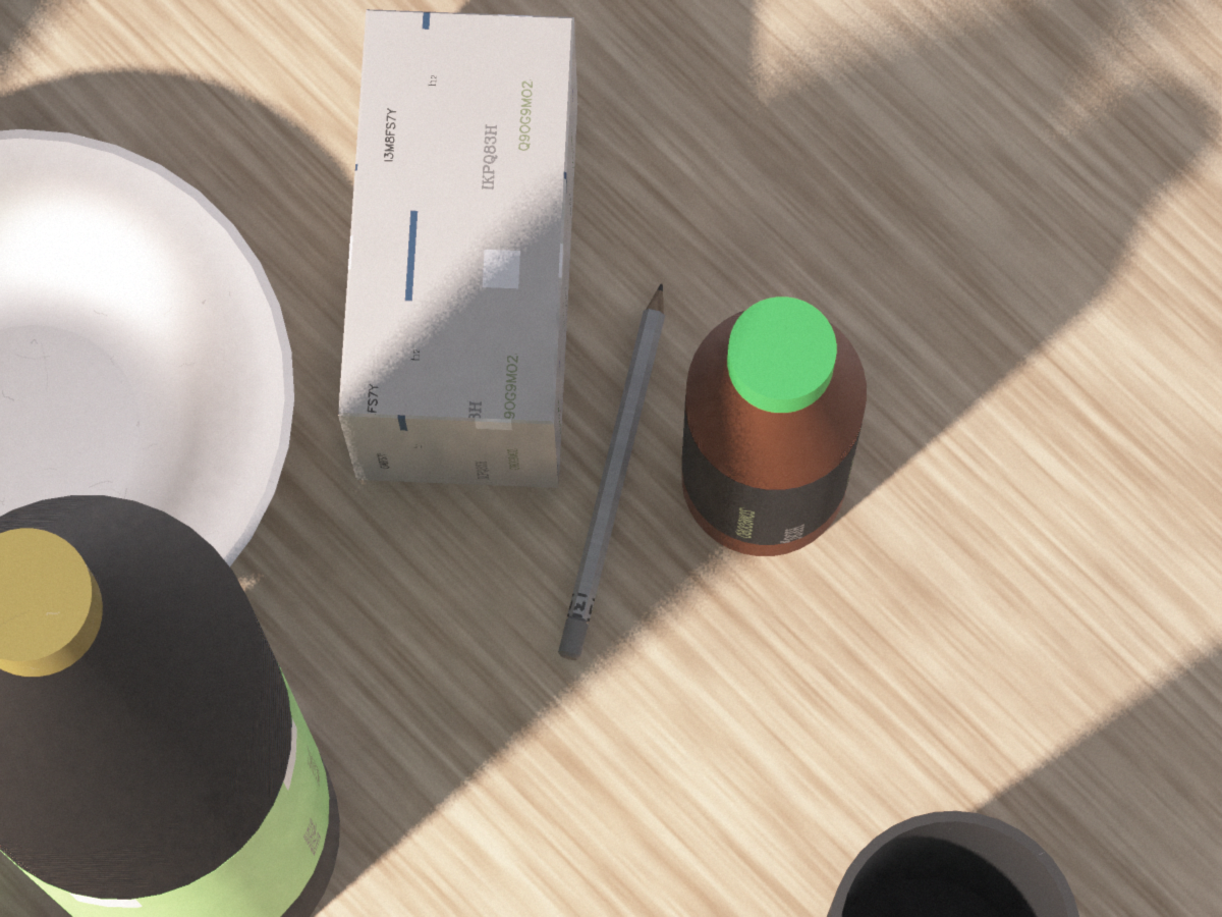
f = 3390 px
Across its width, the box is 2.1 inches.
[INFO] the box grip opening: 2.1 inches
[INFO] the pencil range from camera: 34.1 inches
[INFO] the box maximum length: 4.6 inches
